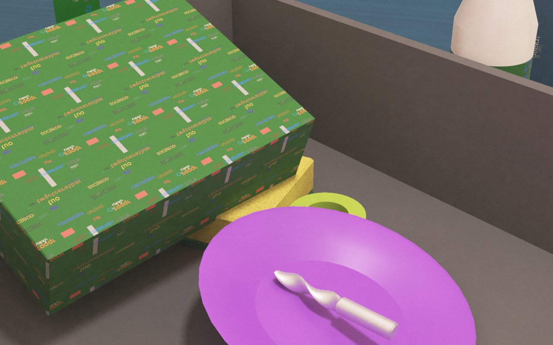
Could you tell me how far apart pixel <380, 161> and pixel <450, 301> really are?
Measured in 3D, the distance from pixel <380, 161> to pixel <450, 301> is 18.3 cm.
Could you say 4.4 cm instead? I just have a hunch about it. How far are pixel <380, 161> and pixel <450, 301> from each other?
A string stretched from pixel <380, 161> to pixel <450, 301> would measure 18.3 cm.
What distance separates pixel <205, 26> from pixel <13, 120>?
The straight-line distance between pixel <205, 26> and pixel <13, 120> is 16.6 cm.
